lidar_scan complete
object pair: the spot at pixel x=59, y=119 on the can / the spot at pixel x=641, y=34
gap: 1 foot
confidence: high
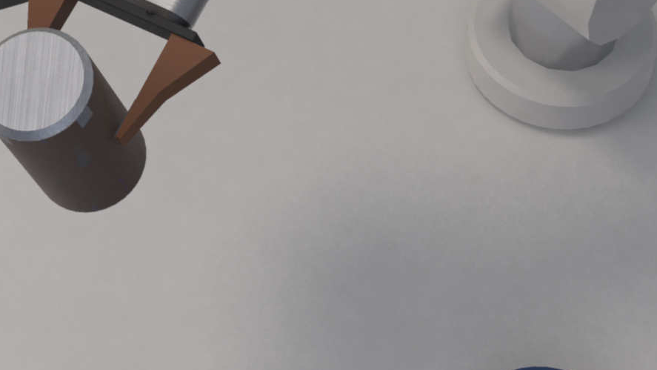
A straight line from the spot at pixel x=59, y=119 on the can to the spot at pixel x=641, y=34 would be 1 foot long.
